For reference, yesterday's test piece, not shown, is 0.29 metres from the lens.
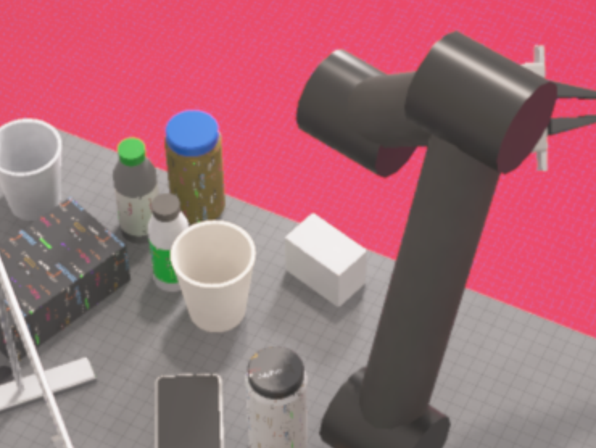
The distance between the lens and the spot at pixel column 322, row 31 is 3.26 metres.
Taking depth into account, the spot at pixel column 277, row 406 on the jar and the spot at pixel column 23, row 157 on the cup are 0.5 metres apart.
